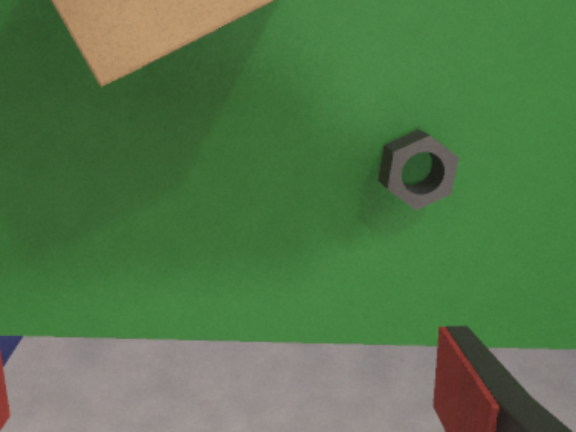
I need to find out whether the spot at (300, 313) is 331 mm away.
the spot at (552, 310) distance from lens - 256 mm
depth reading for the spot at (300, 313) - 242 mm
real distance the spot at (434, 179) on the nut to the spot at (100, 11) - 140 mm
